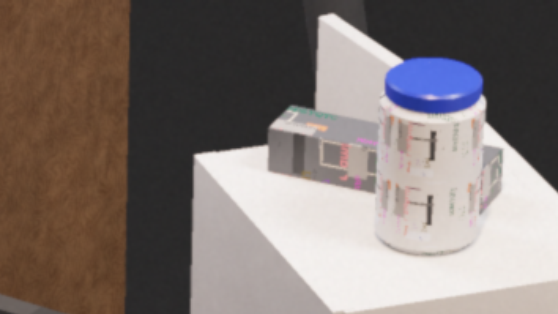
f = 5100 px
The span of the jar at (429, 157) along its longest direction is 0.15 m.
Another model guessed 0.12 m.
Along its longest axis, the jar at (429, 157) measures 0.15 m.
